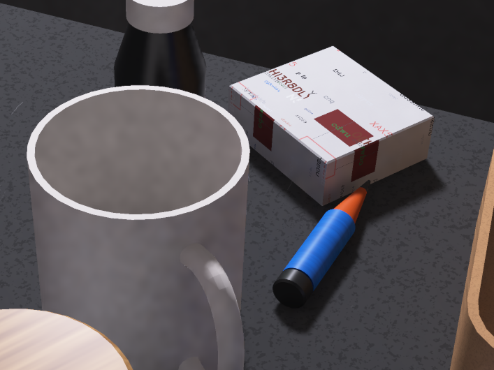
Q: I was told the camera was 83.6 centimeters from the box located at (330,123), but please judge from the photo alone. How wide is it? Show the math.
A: Depth ≈ 62.9 cm
Opposite edges: (259, 153), (396, 90)
Size in the image = sqrt((396 - 259)^2 + (153 - 90)^2) = 151 px
Focal length ≈ 1170 px
Real size = depth * size in the image / focal length = 62.9 * 151 / 1170 = 8.1 cm
